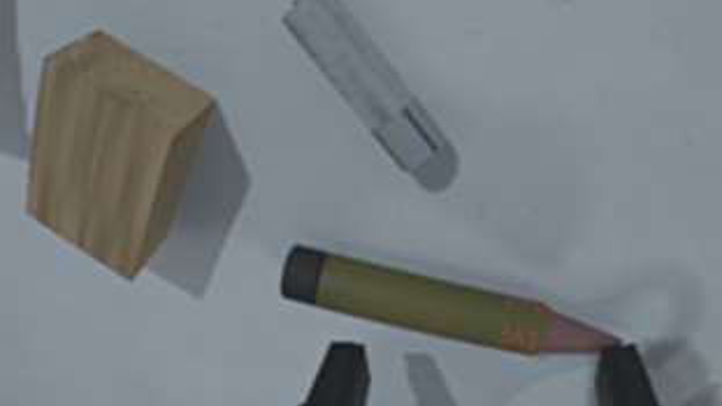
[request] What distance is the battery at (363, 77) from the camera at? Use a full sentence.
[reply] The distance between the lens and the battery at (363, 77) is 129 mm.
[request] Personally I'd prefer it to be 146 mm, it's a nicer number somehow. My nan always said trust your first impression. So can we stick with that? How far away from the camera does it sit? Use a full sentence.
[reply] The camera is separated from the battery at (363, 77) by 129 mm.
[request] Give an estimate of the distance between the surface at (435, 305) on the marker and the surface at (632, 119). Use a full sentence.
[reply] The straight-line distance between the surface at (435, 305) on the marker and the surface at (632, 119) is 77 mm.
